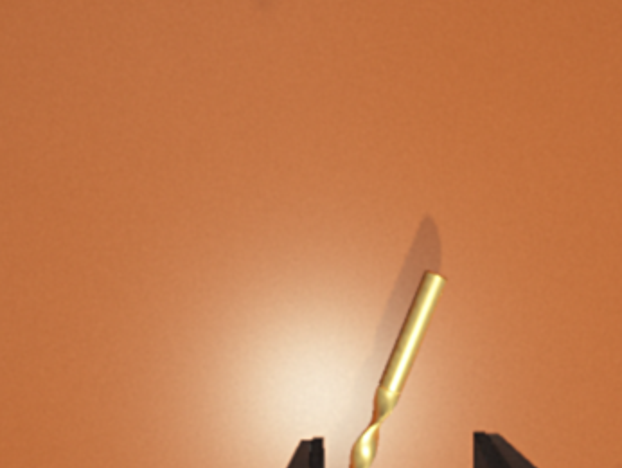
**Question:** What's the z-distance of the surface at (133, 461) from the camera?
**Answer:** 166 mm.

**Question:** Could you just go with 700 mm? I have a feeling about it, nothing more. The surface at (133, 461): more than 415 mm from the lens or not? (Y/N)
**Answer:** N.

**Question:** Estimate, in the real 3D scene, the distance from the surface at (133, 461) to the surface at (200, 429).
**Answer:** 18 mm.

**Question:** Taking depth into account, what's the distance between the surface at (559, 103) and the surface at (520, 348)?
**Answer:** 67 mm.

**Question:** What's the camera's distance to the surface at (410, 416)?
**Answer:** 171 mm.

